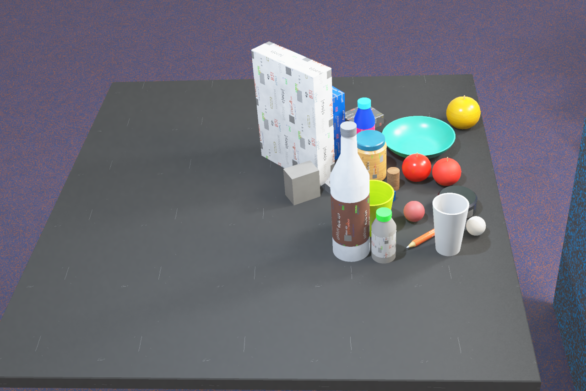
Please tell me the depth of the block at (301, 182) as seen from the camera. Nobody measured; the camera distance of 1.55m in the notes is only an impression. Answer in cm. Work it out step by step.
True size ≈ 8.0 cm
Edge pixels: (284, 188), (319, 177)
Apparent size = √((319 − 284)² + (188 − 177)²) = 37 px
Focal length ≈ 840 px
Distance from the camera = focal length × true size ÷ apparent size = 840 × 8.0 ÷ 37 = 181.6 cm
